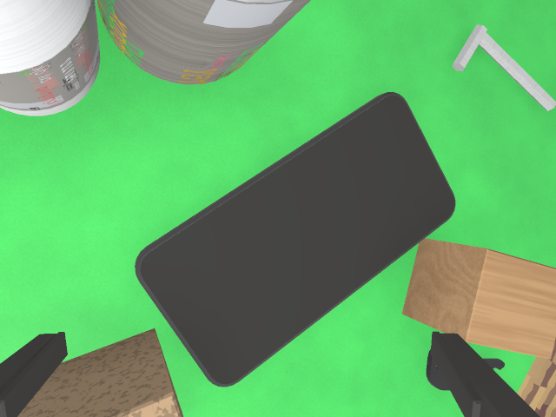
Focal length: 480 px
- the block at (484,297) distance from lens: 22cm
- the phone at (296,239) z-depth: 23cm
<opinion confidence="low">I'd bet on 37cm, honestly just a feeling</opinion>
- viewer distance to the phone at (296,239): 23cm
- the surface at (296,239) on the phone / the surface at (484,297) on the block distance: 9cm
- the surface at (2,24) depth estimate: 11cm
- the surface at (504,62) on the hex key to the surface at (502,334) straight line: 15cm
